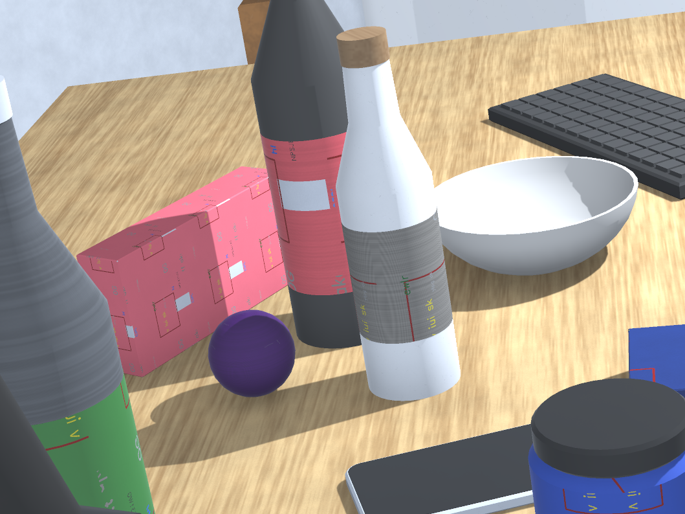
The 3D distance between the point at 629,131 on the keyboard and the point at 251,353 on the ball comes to 49.6 centimetres.
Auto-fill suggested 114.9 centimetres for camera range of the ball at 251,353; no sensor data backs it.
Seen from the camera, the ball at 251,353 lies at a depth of 108 centimetres.
